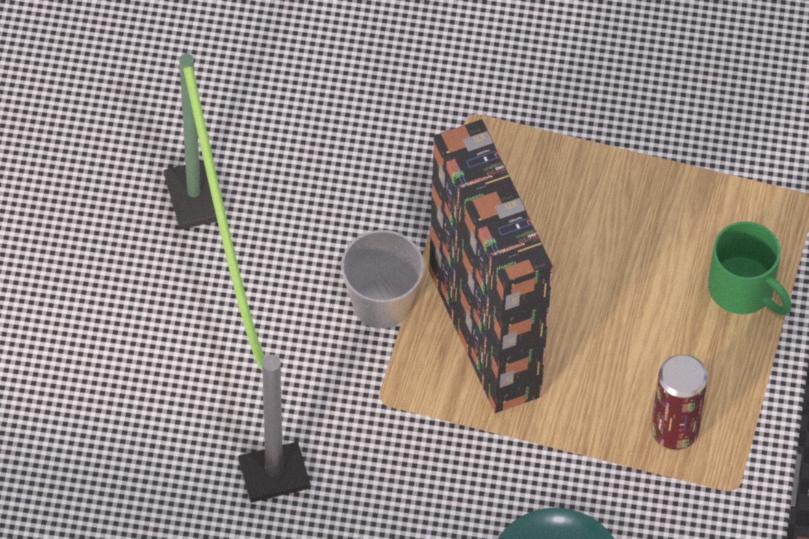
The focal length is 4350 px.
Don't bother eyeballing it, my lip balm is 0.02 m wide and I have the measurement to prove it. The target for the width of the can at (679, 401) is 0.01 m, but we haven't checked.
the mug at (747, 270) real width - 0.07 m
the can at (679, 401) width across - 0.05 m
